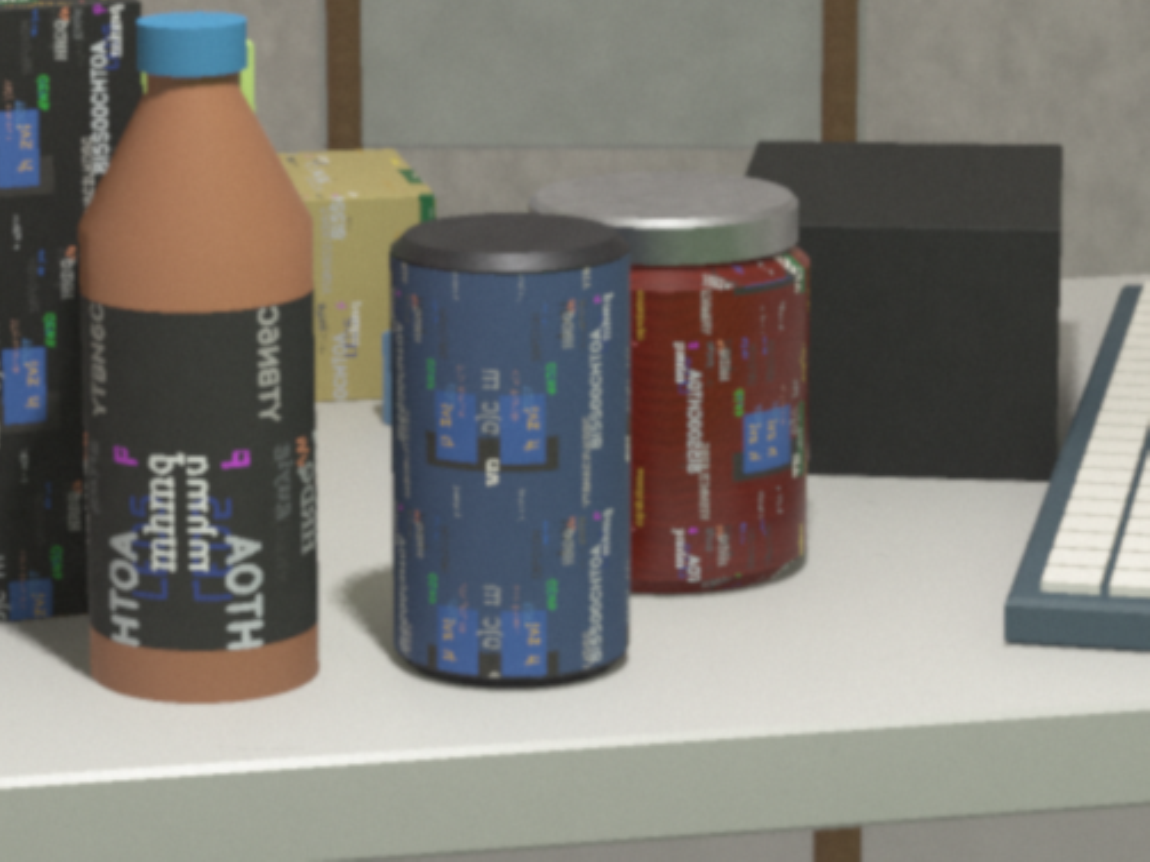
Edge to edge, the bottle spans 0.063m.
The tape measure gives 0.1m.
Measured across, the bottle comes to 0.1m.
